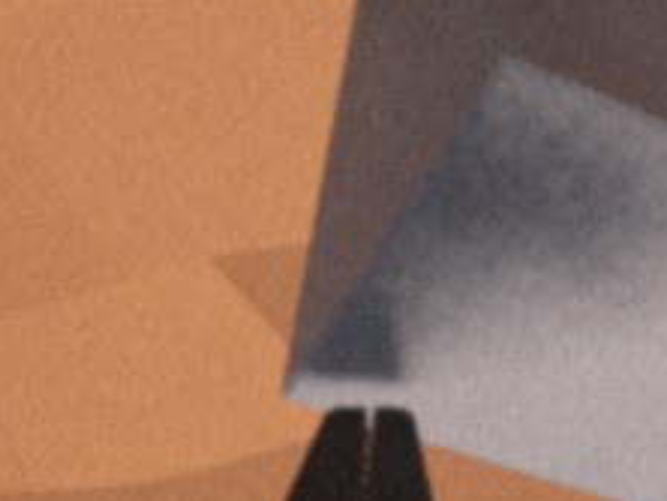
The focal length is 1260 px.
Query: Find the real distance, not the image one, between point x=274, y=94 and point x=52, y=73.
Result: around 3.1 centimeters
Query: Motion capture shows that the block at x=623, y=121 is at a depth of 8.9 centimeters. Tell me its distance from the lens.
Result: 8.9 centimeters
